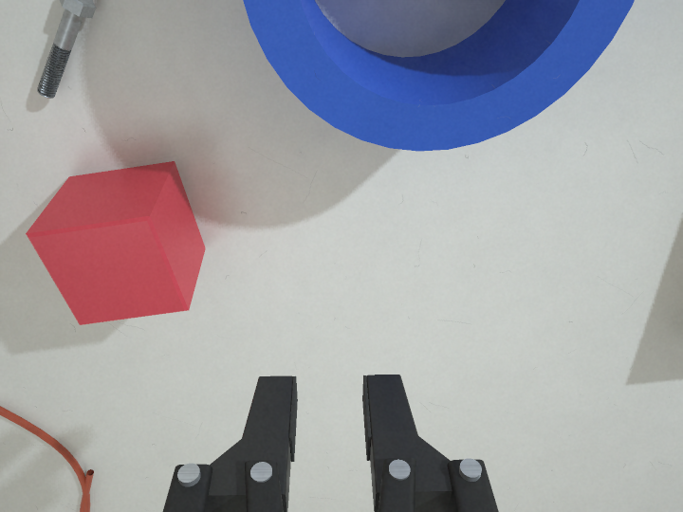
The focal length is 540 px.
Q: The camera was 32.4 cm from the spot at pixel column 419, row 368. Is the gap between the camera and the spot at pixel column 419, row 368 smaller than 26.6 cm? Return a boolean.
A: false
